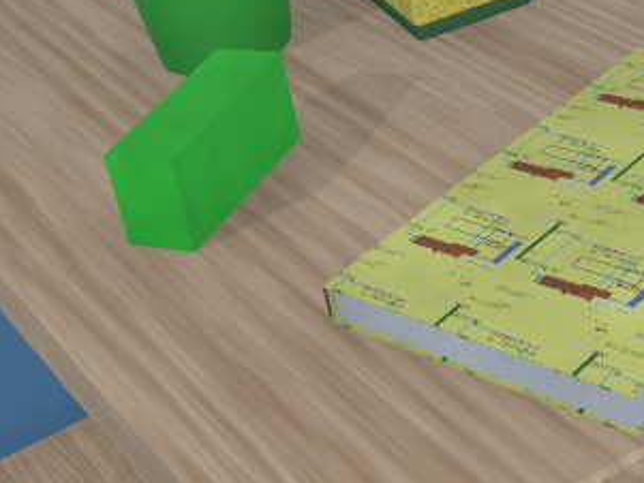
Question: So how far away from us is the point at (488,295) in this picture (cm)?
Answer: 57.7

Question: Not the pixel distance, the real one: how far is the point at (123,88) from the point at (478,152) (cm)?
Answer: 18.9

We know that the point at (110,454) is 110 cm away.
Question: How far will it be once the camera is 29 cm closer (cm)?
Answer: 81

